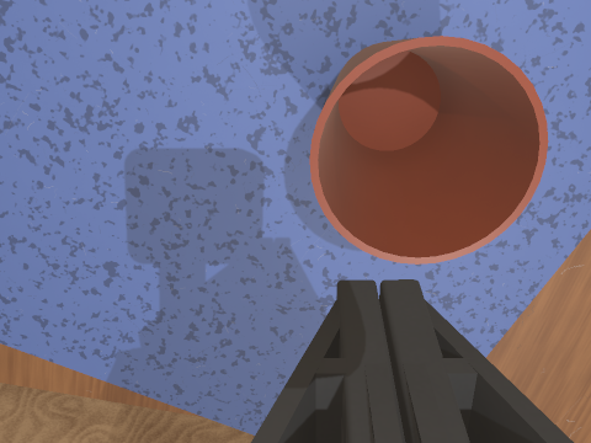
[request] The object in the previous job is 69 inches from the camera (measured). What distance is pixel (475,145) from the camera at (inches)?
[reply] 9.3 inches
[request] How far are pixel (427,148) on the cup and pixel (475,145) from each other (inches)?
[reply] 1.6 inches
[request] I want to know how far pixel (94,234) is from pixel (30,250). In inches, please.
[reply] 1.6 inches
